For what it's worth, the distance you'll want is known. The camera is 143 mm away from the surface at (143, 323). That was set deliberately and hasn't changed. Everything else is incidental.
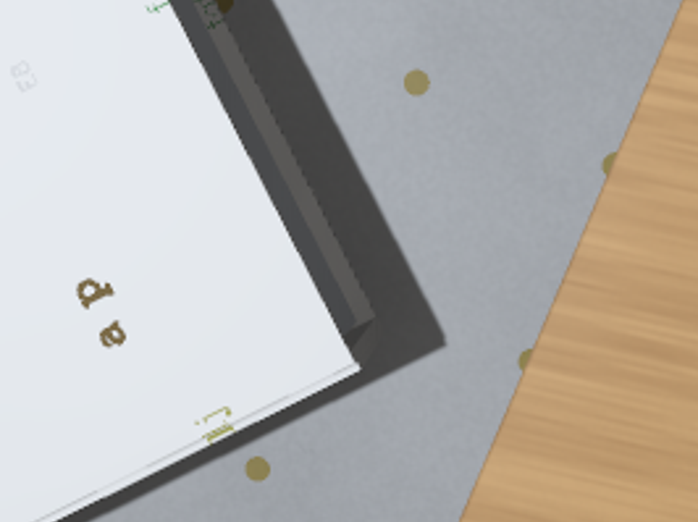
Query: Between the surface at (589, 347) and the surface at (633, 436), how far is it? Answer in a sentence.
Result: I get 14 mm.
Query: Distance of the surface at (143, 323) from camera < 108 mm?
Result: no
